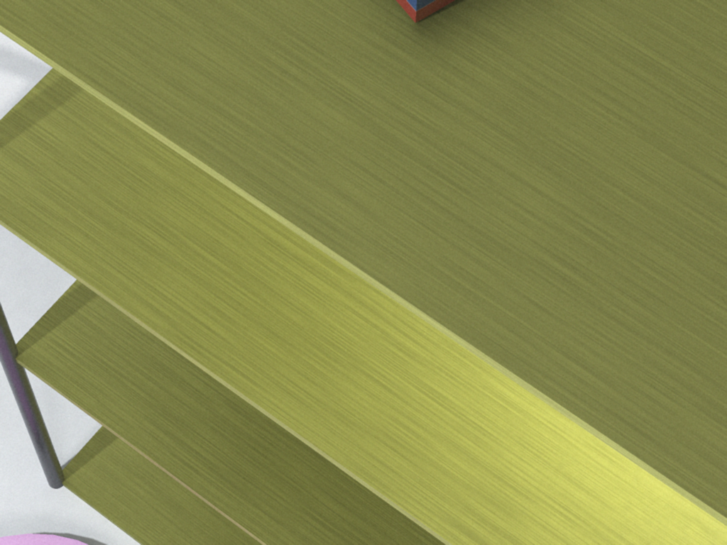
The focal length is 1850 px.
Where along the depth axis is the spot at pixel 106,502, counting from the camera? The spot at pixel 106,502 sits 124.1 centimetres from the camera.
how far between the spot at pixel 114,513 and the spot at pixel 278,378 The 3D distance between the spot at pixel 114,513 and the spot at pixel 278,378 comes to 42.4 centimetres.
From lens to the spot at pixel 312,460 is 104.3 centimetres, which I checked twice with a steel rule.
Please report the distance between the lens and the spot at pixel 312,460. The spot at pixel 312,460 has a depth from the camera of 104.3 centimetres.
